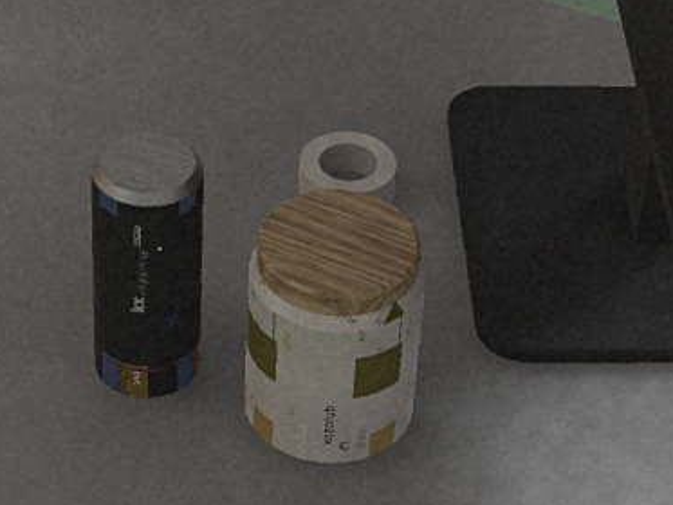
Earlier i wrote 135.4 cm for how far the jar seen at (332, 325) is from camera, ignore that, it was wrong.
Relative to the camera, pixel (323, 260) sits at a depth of 117.3 cm.
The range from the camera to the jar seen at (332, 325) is 116.7 cm.
